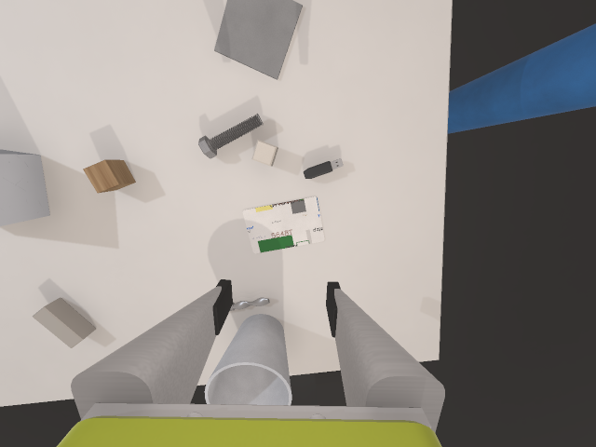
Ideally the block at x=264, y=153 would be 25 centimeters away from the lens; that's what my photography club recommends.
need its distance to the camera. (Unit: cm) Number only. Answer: 21.8
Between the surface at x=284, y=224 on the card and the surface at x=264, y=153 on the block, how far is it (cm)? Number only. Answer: 8.2
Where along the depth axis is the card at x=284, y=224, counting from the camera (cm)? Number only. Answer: 25.7
